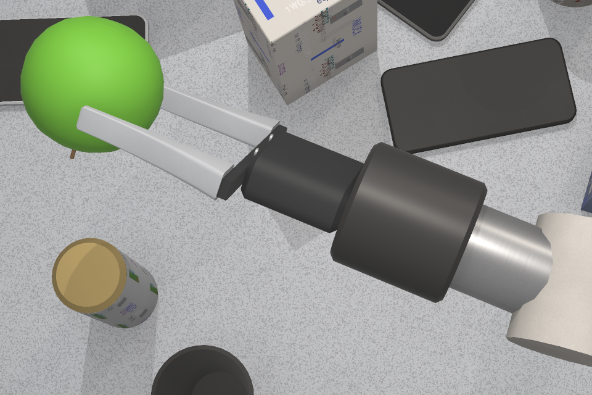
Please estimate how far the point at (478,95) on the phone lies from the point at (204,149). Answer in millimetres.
227 mm

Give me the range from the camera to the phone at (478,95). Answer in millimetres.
Roughly 991 mm.

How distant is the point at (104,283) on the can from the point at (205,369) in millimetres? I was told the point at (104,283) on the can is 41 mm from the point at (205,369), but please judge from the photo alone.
Approximately 134 mm.

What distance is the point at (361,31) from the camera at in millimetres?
Depth: 939 mm.

